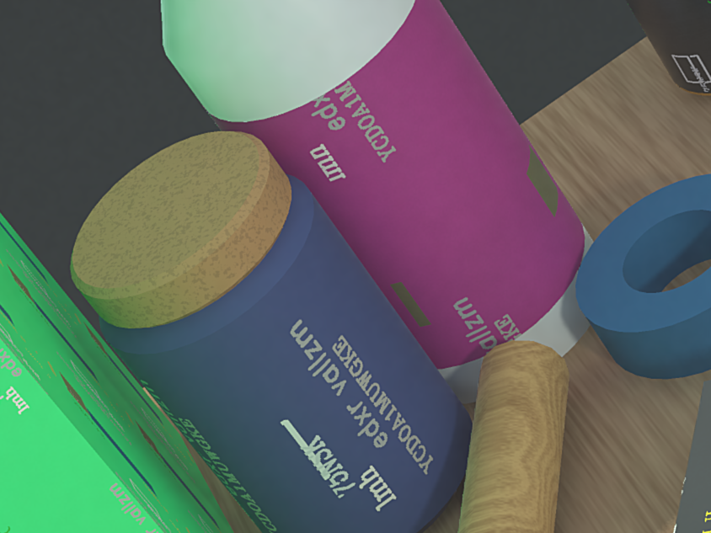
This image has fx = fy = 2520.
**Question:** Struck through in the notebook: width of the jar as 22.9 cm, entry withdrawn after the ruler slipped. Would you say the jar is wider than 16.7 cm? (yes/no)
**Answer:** No

